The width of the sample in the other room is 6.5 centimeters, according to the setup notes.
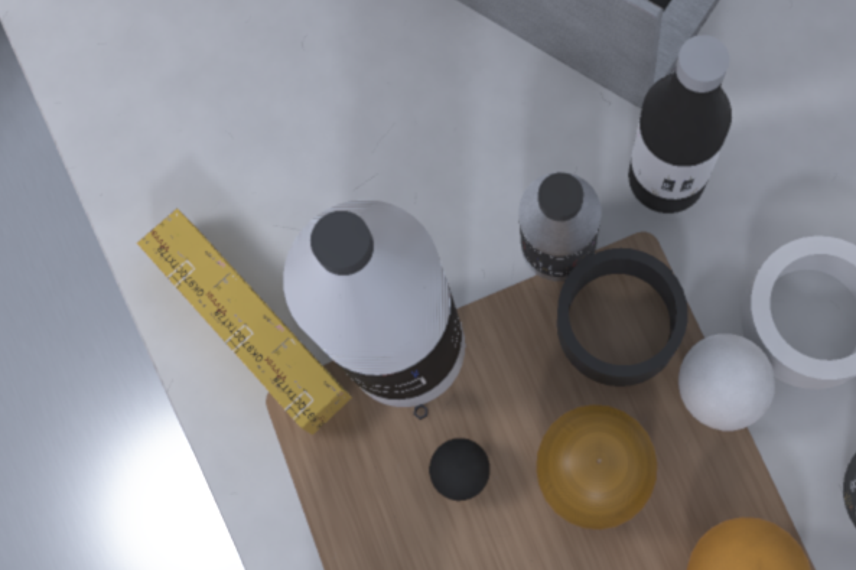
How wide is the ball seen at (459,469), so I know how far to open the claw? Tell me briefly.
4.2 centimeters wide.

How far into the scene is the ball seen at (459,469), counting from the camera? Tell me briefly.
That's 83.9 centimeters.

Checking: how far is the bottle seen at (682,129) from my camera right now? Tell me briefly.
It's about 79 centimeters away.

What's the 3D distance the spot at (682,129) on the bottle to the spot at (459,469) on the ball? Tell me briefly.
About 27.7 centimeters, straight-line.

